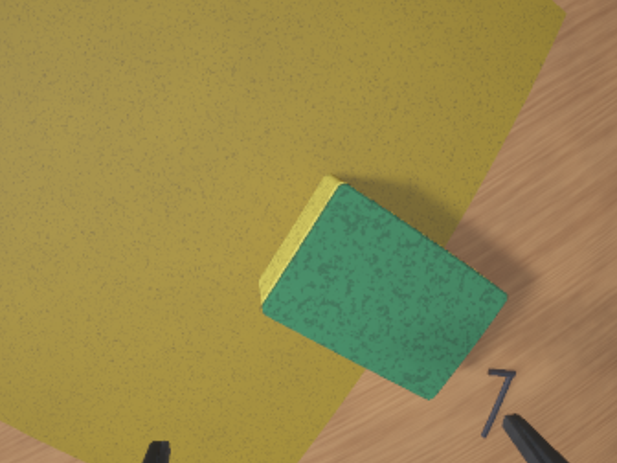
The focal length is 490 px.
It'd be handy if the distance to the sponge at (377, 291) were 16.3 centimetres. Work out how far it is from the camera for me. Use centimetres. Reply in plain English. Along the camera's viewing axis, the sponge at (377, 291) is 20.3 centimeters out.
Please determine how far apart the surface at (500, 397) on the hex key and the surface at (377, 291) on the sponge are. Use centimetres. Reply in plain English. The 3D distance between the surface at (500, 397) on the hex key and the surface at (377, 291) on the sponge comes to 13.3 centimeters.
